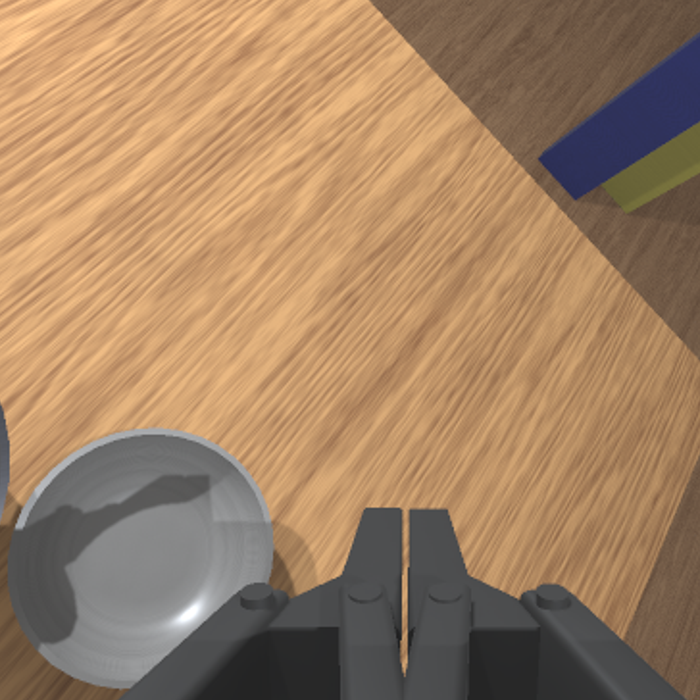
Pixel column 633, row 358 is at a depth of 51.9 cm.
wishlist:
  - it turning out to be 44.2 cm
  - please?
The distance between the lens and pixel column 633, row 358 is 51.9 cm.
